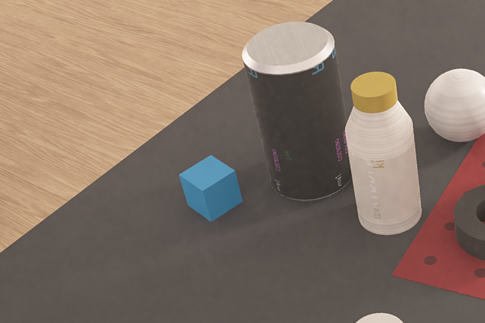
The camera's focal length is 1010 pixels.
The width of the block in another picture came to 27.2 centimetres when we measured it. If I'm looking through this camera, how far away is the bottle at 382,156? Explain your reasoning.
Actual size ≈ 4.6 cm
Endpoints: (349, 157), (415, 149)
Size in the image = √((415 − 349)² + (157 − 149)²) = 66 px
Depth = focal length × actual size ÷ size in the image = 1010 × 4.6 ÷ 66 = 70.4 cm
